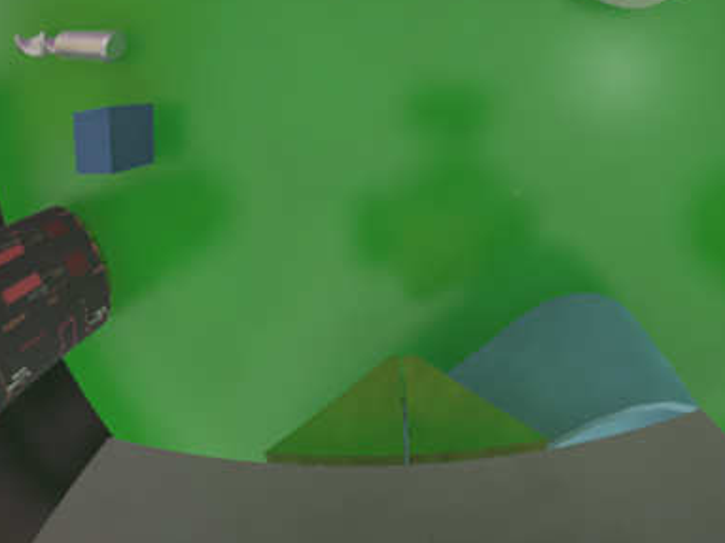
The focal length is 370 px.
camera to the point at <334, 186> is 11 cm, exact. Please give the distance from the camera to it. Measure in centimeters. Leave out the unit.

11

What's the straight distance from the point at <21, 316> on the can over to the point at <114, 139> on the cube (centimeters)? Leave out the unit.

7.5

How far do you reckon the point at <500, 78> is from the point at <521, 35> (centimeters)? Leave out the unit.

1.5

